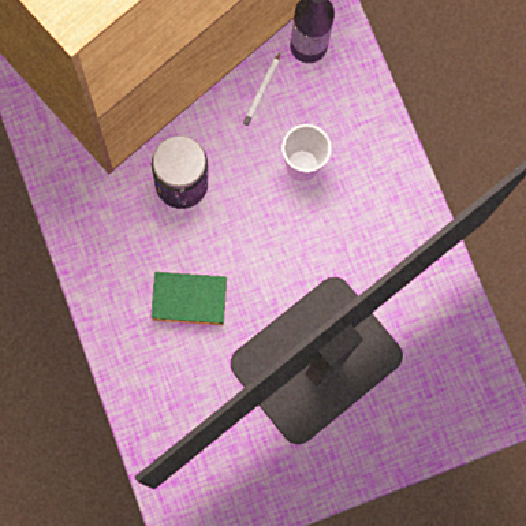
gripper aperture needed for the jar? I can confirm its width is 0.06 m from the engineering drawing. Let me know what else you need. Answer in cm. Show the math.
Real span ≈ 6.0 cm (as stated)
There's nothing to calculate: the width is 6.0 cm.
